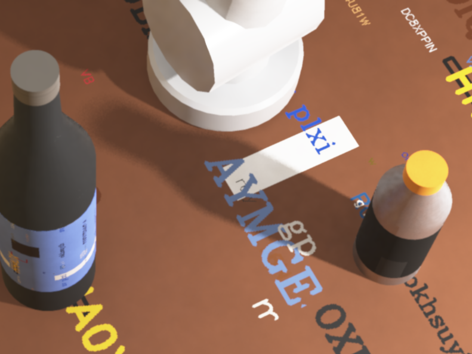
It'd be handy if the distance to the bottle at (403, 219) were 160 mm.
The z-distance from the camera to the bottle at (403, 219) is 1018 mm.
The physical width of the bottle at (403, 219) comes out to 55 mm.
